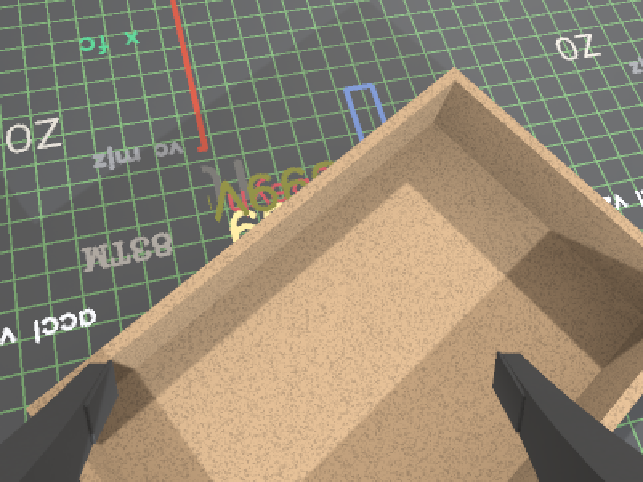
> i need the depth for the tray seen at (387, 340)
26.9 cm
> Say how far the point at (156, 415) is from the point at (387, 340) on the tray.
11.1 cm
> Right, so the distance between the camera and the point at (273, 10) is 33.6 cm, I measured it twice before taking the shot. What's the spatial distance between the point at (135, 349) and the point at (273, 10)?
21.7 cm
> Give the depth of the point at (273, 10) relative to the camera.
33.6 cm
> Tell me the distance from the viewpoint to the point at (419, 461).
25.1 cm
